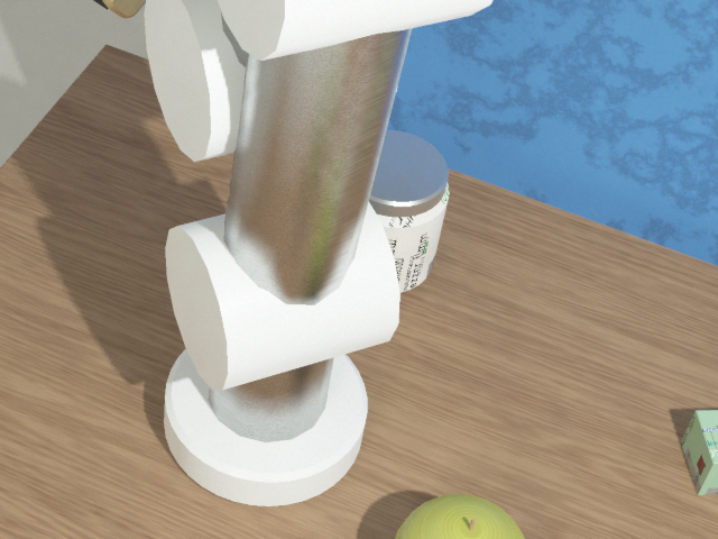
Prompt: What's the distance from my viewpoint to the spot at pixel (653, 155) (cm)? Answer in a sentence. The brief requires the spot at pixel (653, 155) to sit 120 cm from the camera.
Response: The spot at pixel (653, 155) has a depth from the camera of 130.5 centimeters.

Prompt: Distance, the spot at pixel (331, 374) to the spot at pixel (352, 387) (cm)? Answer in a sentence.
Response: The vector from the spot at pixel (331, 374) to the spot at pixel (352, 387) has a length of 1.7 centimeters.

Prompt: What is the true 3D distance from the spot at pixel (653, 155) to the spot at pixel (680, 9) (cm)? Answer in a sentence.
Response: The distance from the spot at pixel (653, 155) to the spot at pixel (680, 9) is 14.9 centimeters.

